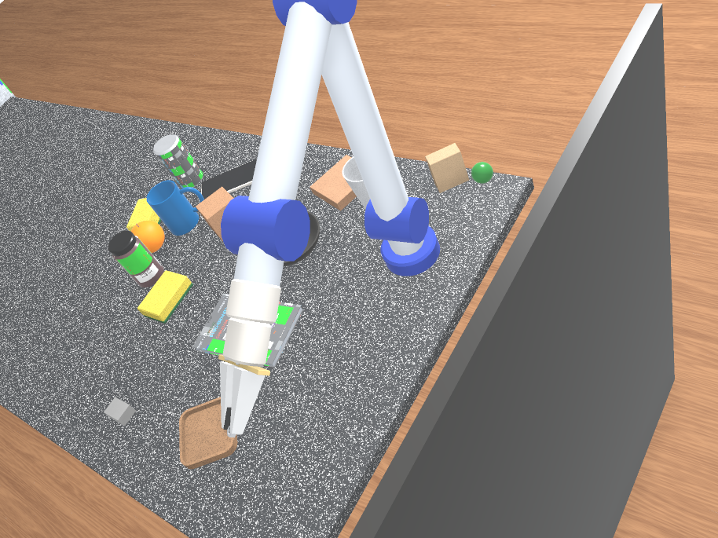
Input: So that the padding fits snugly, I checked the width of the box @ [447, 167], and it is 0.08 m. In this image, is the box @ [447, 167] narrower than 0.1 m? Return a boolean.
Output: true
